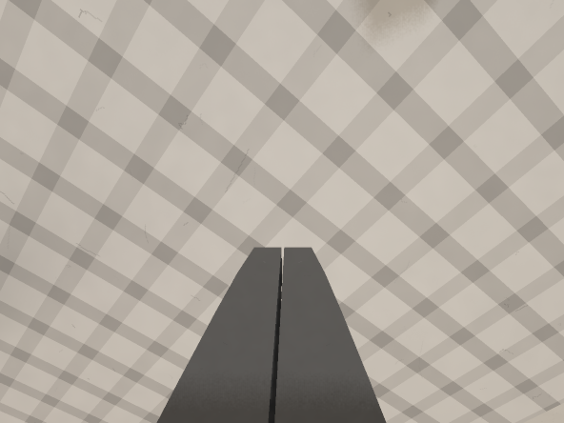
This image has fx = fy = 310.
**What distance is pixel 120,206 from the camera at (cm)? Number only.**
19.9

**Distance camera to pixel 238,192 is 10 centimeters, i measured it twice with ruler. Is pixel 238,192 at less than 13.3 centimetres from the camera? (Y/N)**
Y

